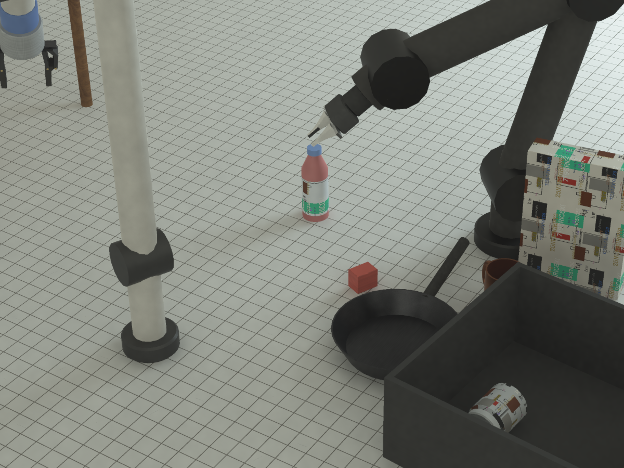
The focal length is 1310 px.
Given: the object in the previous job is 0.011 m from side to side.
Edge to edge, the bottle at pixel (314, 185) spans 0.05 m.
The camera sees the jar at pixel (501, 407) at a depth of 2.15 m.
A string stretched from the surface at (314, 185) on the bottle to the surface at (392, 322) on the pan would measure 0.39 m.
